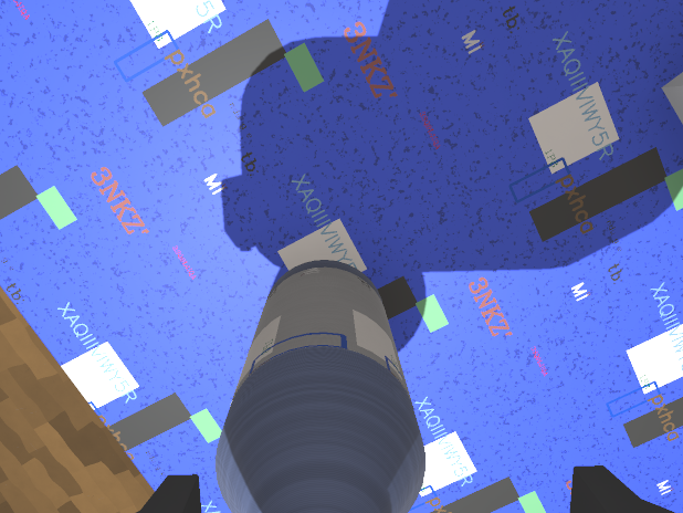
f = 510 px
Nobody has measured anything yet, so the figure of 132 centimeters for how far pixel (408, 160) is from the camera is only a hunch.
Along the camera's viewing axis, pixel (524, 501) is 33 centimeters out.
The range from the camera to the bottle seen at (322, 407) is 15 centimeters.
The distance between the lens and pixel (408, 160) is 27 centimeters.
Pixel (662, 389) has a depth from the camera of 31 centimeters.
